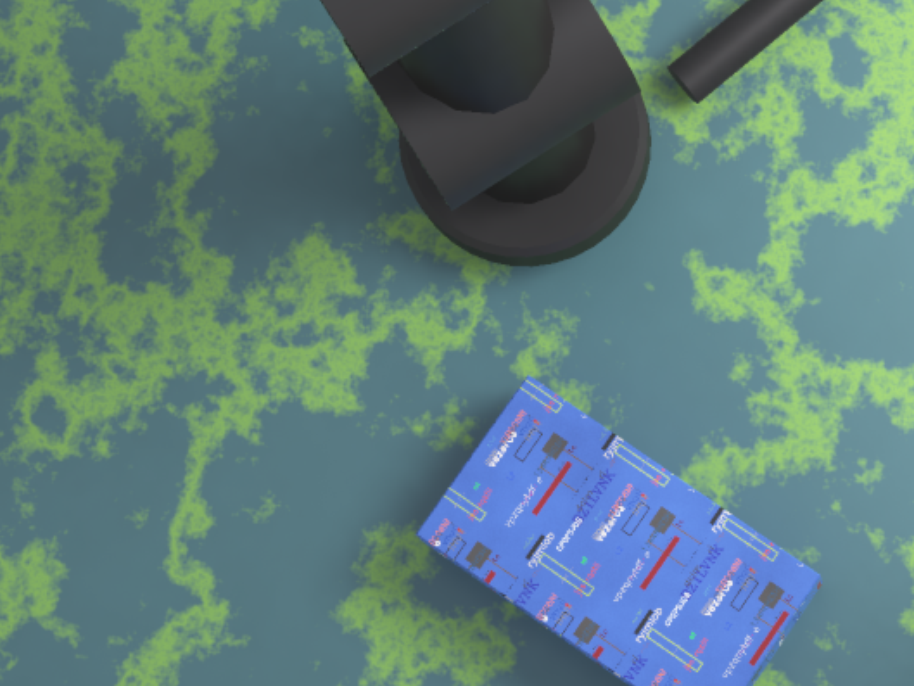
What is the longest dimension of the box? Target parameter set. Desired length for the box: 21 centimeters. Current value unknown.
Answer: 18 centimeters
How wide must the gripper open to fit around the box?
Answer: 10 centimeters
